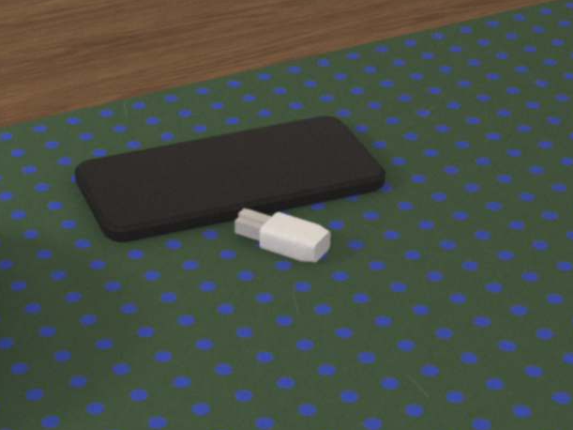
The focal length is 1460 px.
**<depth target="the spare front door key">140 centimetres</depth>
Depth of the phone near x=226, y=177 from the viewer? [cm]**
70.7

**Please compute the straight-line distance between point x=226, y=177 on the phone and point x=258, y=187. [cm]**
1.8

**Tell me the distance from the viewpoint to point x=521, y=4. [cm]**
251.2

